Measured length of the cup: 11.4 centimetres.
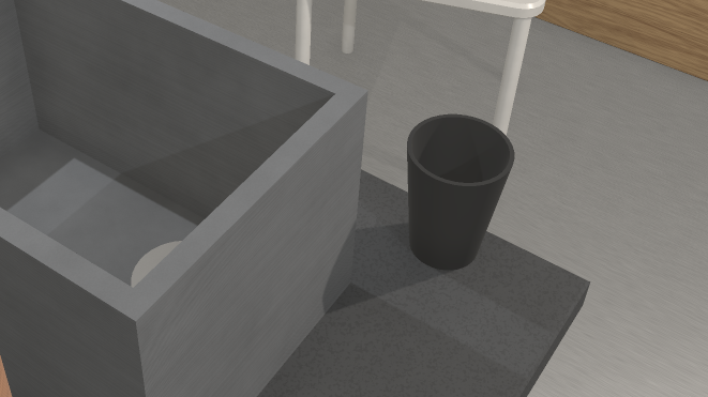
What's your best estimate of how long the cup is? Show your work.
Physical size ≈ 11.4 cm (your figure)
No estimate is needed, so the answer is 11.4 cm.
